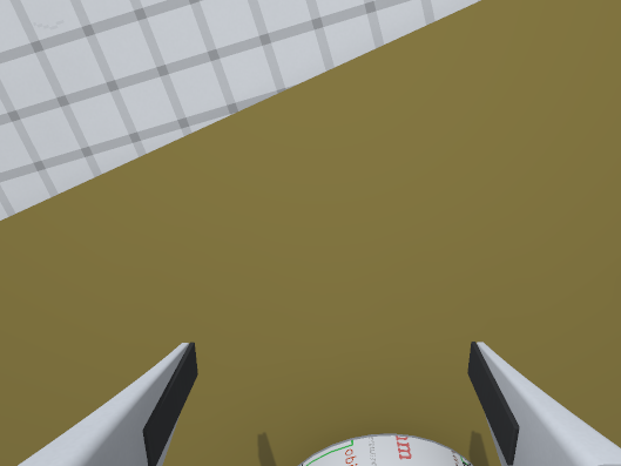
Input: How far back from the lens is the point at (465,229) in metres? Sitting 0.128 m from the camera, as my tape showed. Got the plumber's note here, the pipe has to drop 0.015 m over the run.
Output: 0.128 meters
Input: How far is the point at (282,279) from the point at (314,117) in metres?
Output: Approximately 0.052 meters
